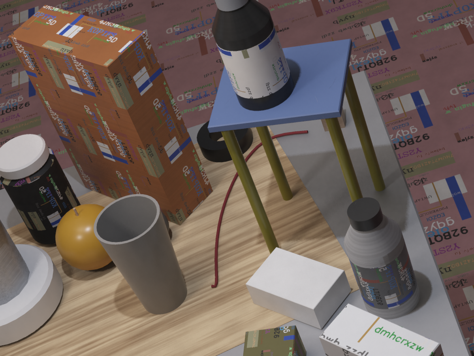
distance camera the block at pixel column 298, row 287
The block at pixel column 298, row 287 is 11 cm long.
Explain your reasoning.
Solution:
True size = 11.0 cm (from the question)
Edge pixels: (256, 270), (341, 303)
Size in the image = √((341 - 256)² + (303 - 270)²) = 91 px
Focal length ≈ 1260 px
Depth = focal length × true size / size in the image = 1260 × 11.0 / 91 = 152.3 cm
